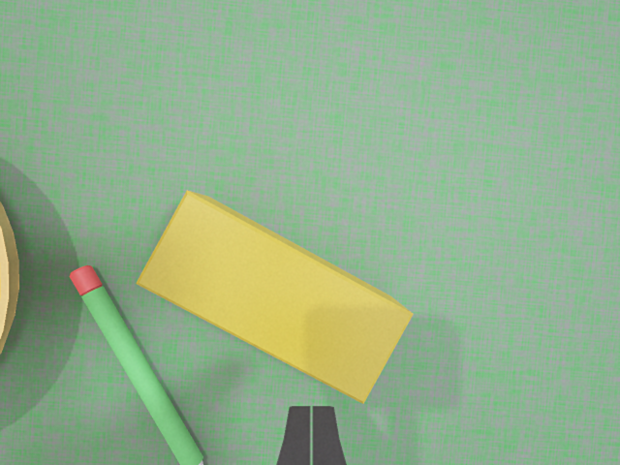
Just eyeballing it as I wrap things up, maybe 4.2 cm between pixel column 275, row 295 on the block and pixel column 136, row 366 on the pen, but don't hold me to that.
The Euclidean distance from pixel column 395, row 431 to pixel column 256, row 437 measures 7.2 cm.
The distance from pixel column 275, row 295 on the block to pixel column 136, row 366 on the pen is 8.4 cm.
